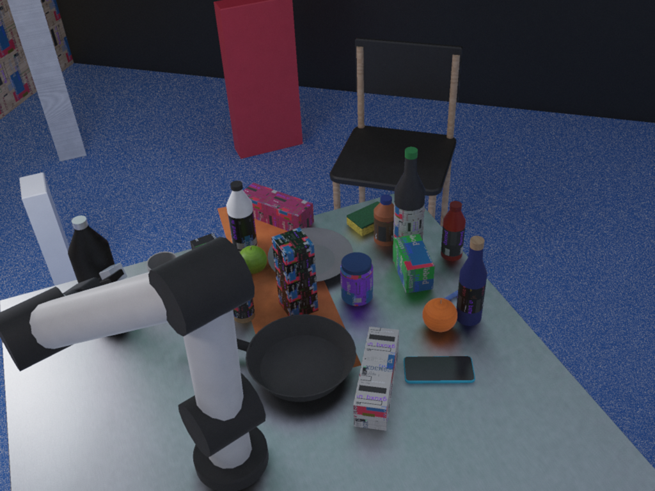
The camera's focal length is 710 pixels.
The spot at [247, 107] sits 359 cm from the camera.
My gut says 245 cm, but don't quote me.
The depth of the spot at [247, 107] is 359 cm.
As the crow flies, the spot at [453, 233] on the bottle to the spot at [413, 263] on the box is 14 cm.
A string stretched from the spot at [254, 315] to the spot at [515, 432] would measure 65 cm.
